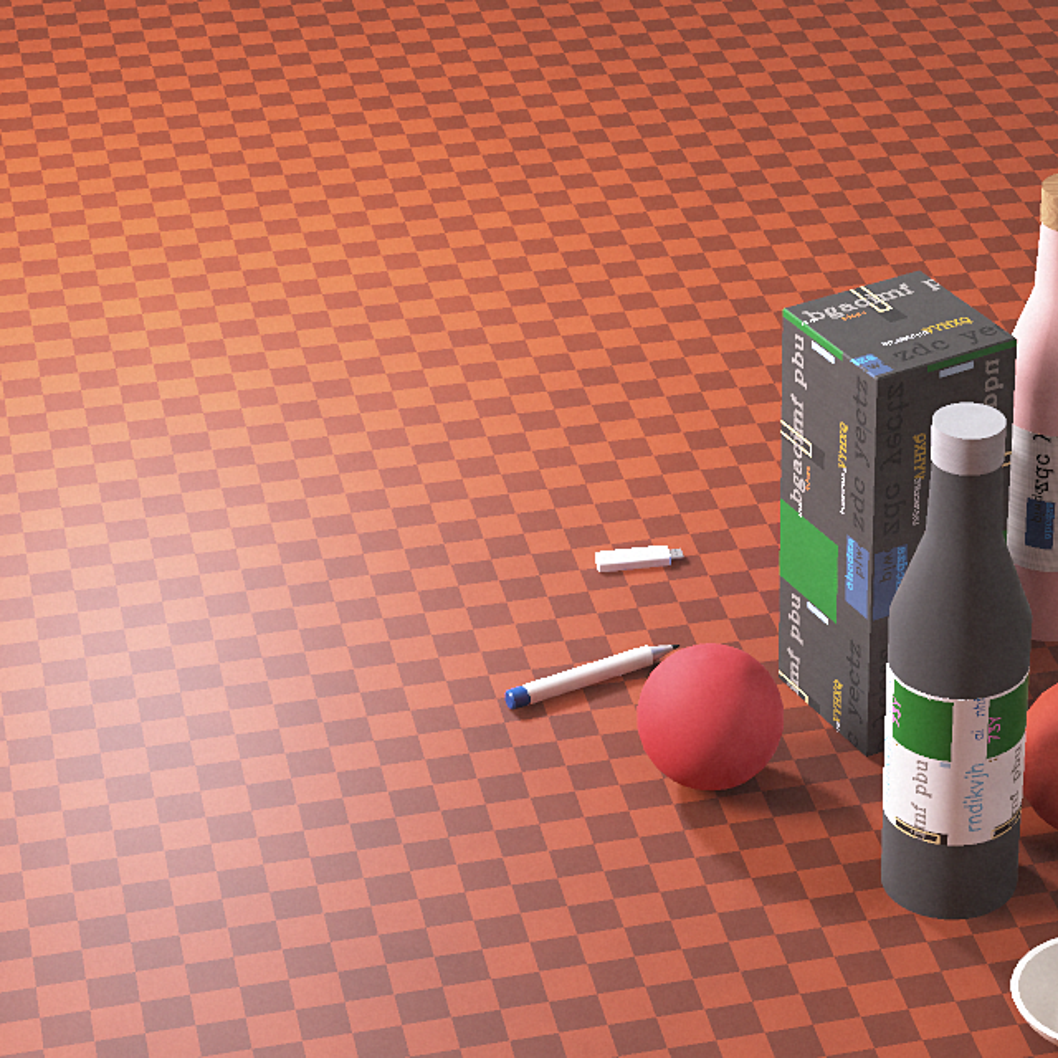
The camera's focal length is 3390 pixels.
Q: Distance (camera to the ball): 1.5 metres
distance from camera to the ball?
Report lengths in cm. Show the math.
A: Depth ≈ 150.0 cm (as stated)
Answer: 150.0 cm
